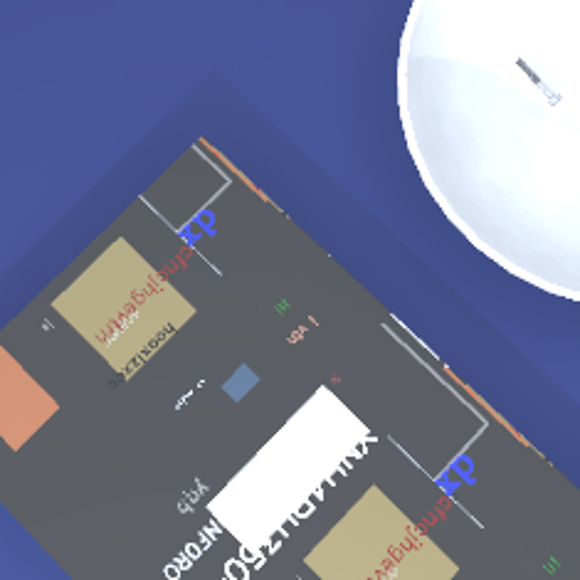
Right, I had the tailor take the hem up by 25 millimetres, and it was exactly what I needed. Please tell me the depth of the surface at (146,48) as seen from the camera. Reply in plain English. 433 millimetres from the camera.
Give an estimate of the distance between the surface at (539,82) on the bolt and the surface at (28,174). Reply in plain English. Just about 214 millimetres.
